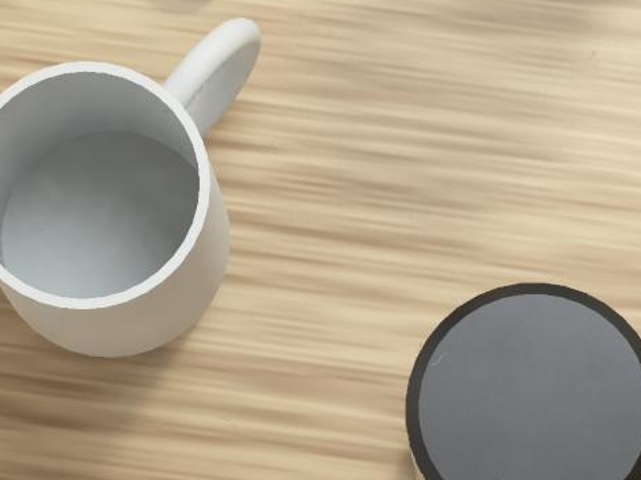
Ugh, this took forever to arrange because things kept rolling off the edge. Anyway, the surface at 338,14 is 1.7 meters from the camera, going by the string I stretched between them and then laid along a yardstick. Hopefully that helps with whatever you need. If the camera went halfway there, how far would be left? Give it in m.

0.85 meters.

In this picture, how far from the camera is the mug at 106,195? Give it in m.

1.69 meters.

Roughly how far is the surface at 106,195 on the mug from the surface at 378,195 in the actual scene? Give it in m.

0.08 meters.

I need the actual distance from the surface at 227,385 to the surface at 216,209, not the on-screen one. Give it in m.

0.08 meters.

